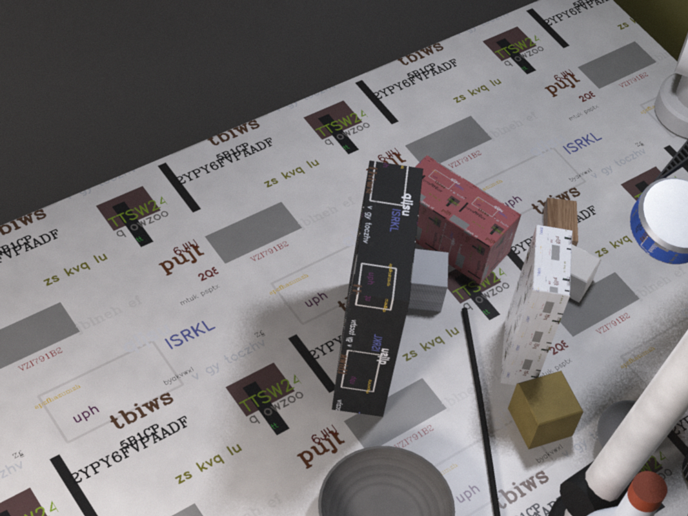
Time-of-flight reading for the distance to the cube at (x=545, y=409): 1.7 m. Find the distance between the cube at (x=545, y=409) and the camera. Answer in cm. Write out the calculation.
Depth ≈ 170.0 cm (from the question)
No estimate is needed, so the answer is 170.0 cm.
